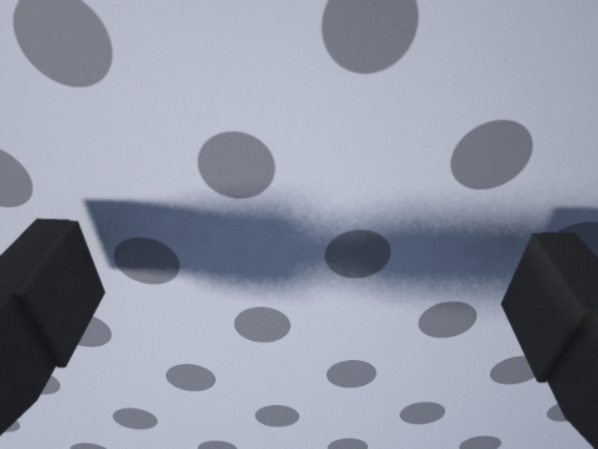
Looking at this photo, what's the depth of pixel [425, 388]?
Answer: 15.3 centimetres or so.
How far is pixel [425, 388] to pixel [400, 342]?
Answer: Roughly 3 centimetres in a straight line.
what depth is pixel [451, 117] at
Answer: It's roughly 8.8 centimetres from the lens.
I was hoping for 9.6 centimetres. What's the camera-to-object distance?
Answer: I'd estimate 8.8 centimetres.
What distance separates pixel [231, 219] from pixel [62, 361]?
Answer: Around 4.8 centimetres, point to point.
